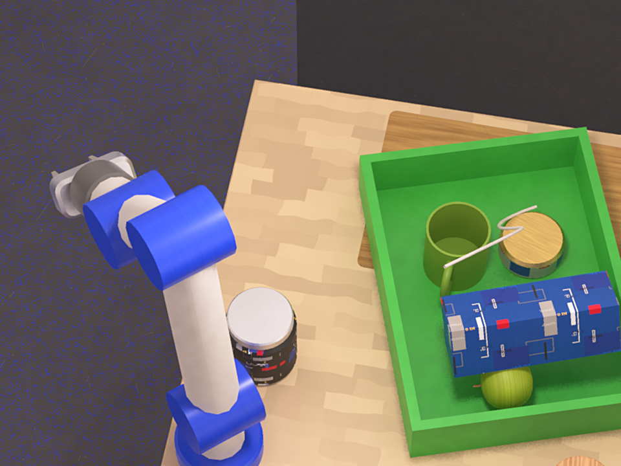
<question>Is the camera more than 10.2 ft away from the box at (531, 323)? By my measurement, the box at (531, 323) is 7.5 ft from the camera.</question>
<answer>no</answer>
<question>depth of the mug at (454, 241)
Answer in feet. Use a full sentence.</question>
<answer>In camera coordinates, the mug at (454, 241) has a depth of 8.1 ft.</answer>
